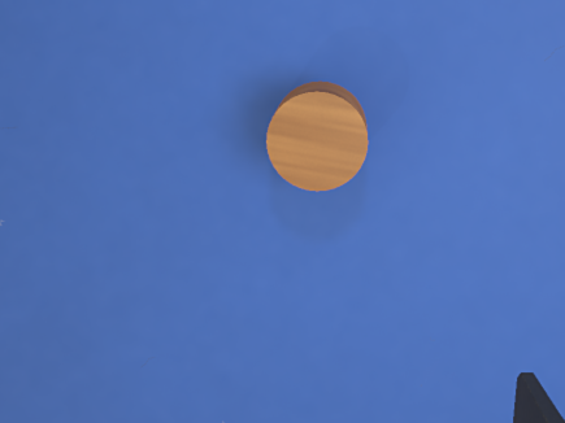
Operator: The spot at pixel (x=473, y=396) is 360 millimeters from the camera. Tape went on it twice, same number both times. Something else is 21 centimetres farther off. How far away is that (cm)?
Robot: 57 centimetres
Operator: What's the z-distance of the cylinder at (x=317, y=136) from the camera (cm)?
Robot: roughly 29.7 centimetres
